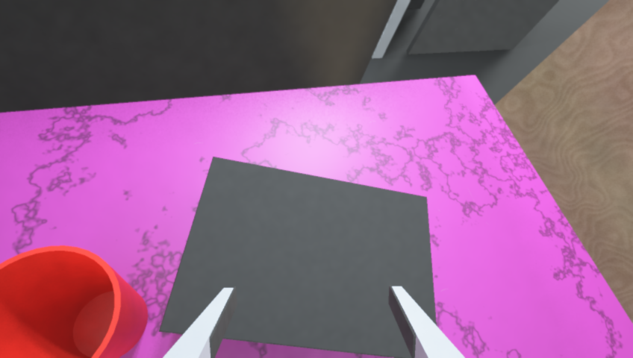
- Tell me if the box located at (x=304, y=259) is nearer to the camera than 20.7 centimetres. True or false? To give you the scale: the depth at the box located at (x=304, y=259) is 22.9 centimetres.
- false
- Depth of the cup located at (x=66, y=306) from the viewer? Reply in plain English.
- The z-distance from the camera to the cup located at (x=66, y=306) is 23.4 centimetres.
